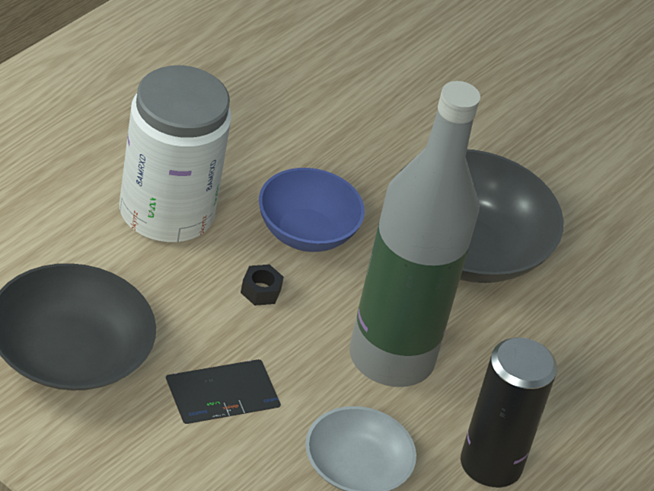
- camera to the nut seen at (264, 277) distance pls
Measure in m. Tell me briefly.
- Around 1.96 m.
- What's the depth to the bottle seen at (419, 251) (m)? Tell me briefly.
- About 1.79 m from the camera.
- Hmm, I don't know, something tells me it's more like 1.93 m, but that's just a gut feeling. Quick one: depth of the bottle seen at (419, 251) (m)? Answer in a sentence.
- That's 1.79 m.
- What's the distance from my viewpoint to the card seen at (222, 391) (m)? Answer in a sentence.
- I'd estimate 1.87 m.
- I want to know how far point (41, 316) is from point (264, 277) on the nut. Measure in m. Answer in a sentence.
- The distance is about 0.2 m.
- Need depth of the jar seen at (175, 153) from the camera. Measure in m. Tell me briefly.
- 1.9 m.
